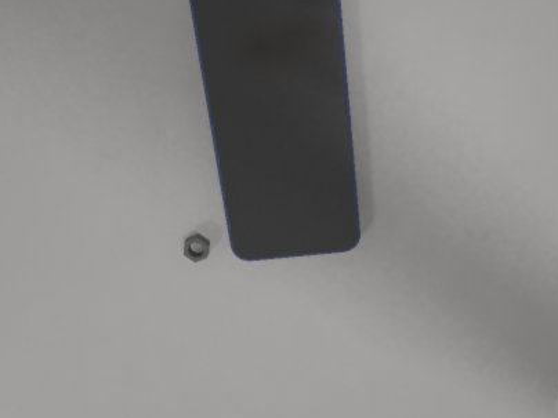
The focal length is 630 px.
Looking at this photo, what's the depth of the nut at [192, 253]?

0.346 metres.

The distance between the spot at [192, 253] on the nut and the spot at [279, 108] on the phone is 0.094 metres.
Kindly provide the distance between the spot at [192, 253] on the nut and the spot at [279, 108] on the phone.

0.094 metres.

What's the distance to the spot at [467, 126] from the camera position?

0.32 metres.

